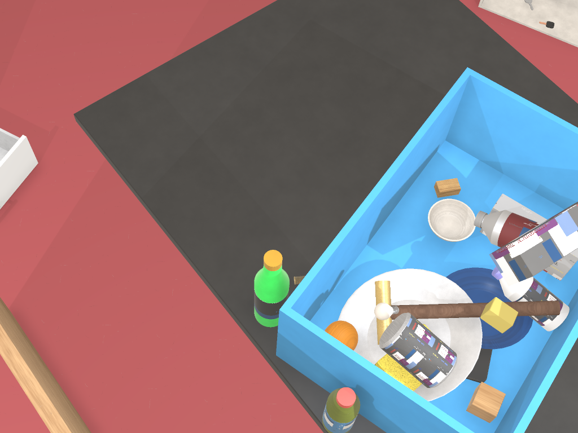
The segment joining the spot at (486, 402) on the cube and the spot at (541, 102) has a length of 0.71 metres.
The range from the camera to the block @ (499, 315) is 1.32 metres.
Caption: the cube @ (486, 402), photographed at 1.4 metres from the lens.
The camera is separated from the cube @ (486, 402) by 1.4 metres.
